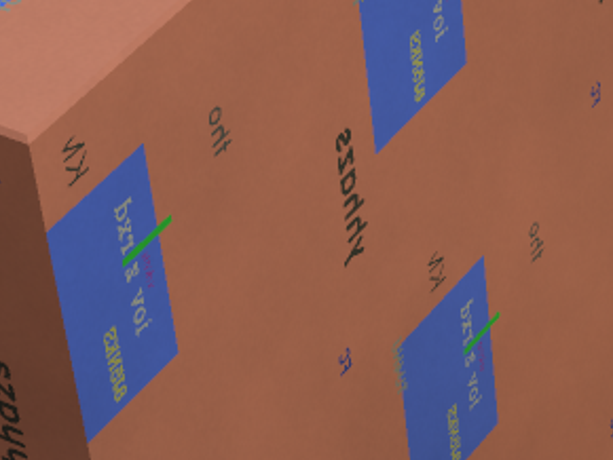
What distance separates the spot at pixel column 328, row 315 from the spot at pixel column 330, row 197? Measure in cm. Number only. 2
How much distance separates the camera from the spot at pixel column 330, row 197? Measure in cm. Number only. 47.4
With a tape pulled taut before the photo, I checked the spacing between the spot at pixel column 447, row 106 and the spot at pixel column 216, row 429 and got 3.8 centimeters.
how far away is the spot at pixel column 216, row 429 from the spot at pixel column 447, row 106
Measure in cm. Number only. 3.8
